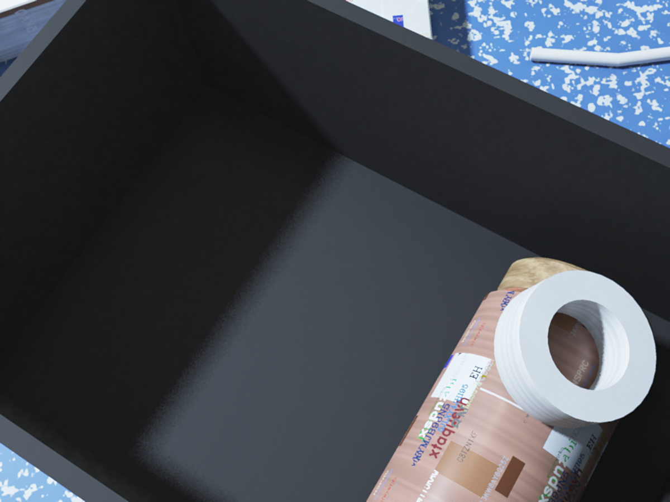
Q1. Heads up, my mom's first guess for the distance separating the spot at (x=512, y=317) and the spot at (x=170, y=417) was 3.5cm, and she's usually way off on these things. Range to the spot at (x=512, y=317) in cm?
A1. 30.2cm.

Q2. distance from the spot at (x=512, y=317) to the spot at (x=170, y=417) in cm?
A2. 17.2cm.

